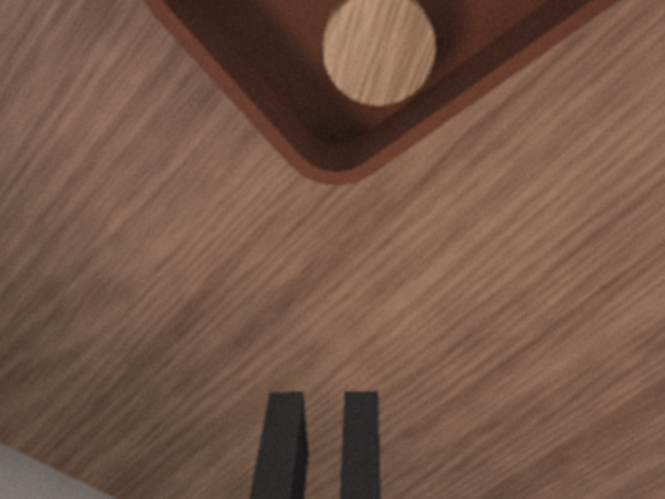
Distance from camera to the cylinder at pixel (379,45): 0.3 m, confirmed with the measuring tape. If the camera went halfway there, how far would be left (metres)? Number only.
0.15
